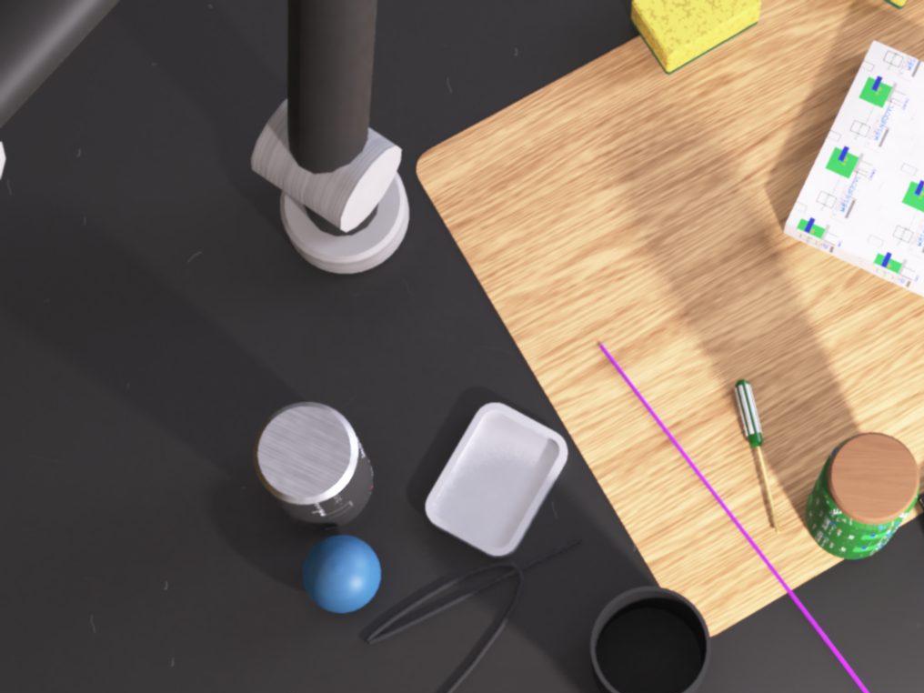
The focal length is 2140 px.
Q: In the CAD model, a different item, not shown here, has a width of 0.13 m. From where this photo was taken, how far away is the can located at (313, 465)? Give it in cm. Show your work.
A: True size ≈ 7.1 cm
Endpoints: (274, 497), (353, 433)
Apparent size = √((353 - 274)² + (497 - 433)²) = 102 px
Distance = focal length · true size / apparent size = 2140 · 7.1 / 102 = 149.0 cm
